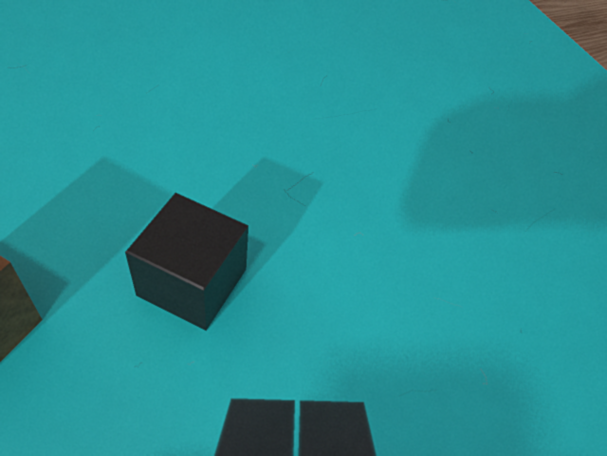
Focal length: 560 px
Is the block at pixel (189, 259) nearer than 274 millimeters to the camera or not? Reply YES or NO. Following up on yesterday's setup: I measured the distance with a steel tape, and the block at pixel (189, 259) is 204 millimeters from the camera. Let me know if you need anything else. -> YES
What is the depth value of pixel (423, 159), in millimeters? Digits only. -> 297
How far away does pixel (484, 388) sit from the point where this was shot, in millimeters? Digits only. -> 223
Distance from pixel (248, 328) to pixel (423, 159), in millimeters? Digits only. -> 136
